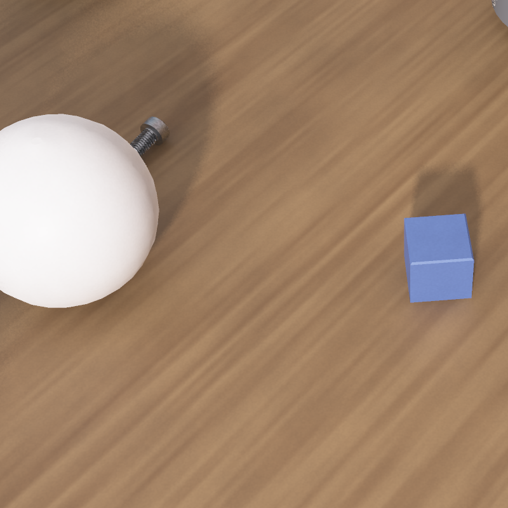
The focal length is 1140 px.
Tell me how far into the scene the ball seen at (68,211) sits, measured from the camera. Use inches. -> 12.1
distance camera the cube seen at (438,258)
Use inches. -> 13.2
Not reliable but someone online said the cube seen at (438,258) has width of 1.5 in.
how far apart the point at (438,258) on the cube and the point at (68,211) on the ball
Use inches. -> 4.2
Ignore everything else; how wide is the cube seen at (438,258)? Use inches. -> 0.8
